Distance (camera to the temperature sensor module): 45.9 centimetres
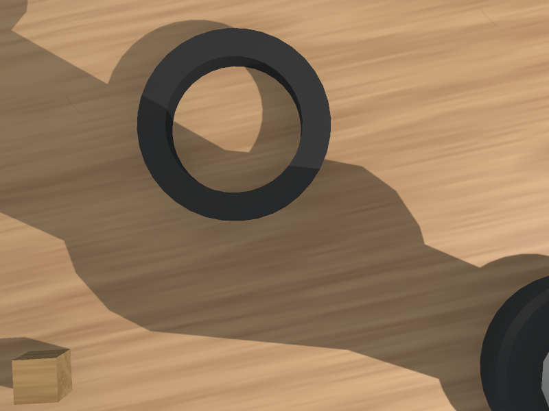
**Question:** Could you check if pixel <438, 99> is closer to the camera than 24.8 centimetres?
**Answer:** no

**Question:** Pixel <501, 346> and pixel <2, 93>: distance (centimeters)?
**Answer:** 31.9 centimetres

